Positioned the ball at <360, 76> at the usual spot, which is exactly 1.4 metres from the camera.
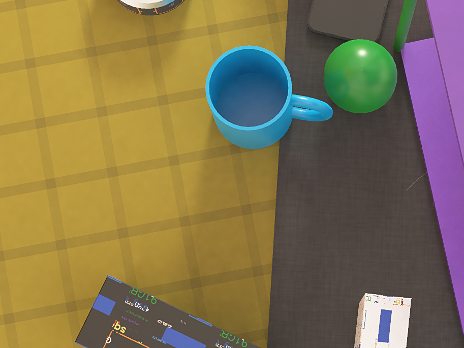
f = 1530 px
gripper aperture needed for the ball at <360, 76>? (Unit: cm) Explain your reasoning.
Distance from the camera ≈ 140.0 cm (as stated)
Edge pixels: (324, 66), (395, 86)
Apparent size = √((395 - 324)² + (86 - 66)²) = 74 px
Physical size = distance from the camera × apparent size / focal length = 140.0 × 74 / 1530 = 6.8 cm
